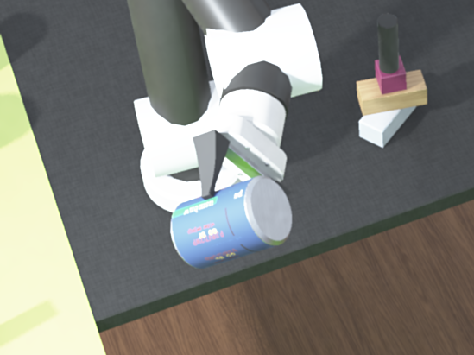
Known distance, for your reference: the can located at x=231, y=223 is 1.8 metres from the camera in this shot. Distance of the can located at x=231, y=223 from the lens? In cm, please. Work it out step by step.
Distance from the camera ≈ 180.0 cm (from the question)
Answer: 180.0 cm
